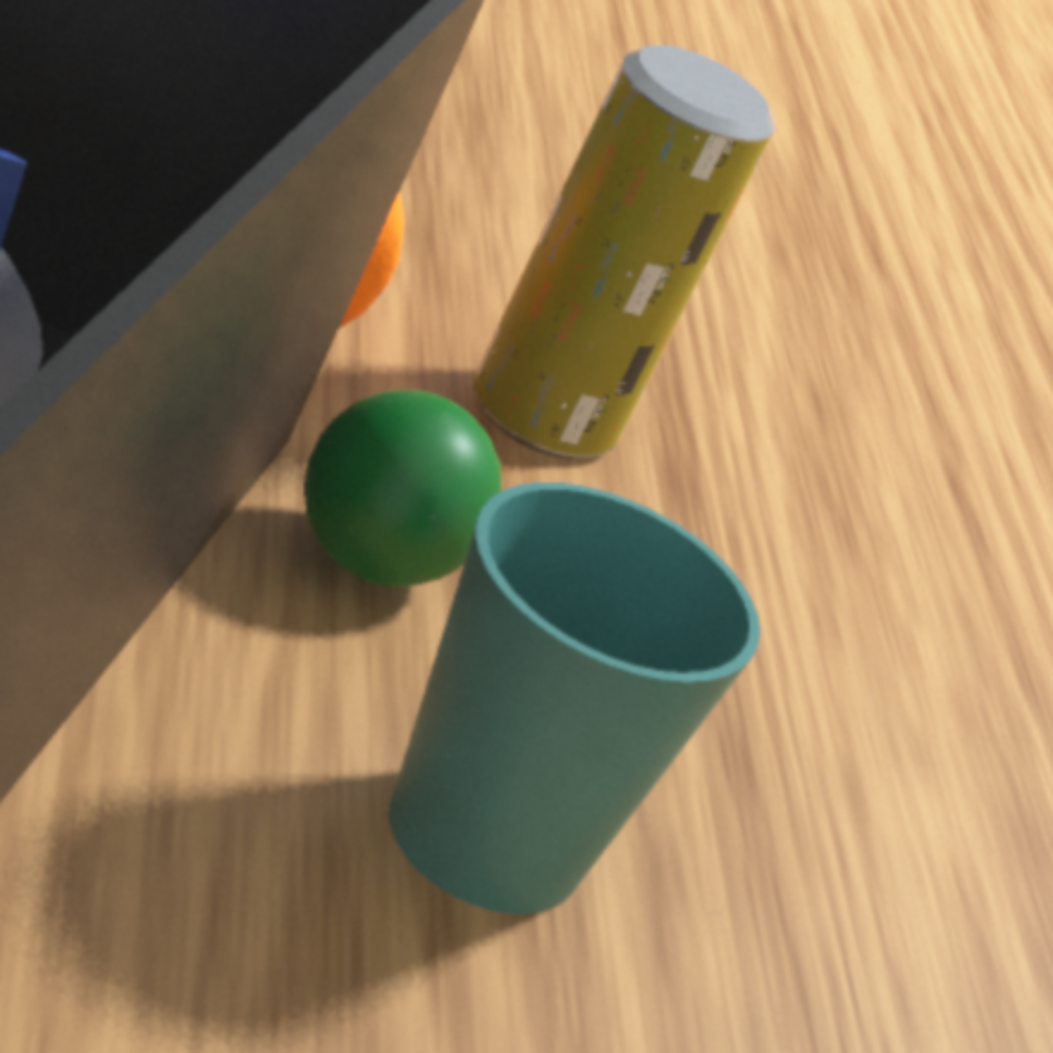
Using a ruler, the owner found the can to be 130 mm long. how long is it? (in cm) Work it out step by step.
Actual span ≈ 13.0 cm, as given
So the length is 13.0 cm.
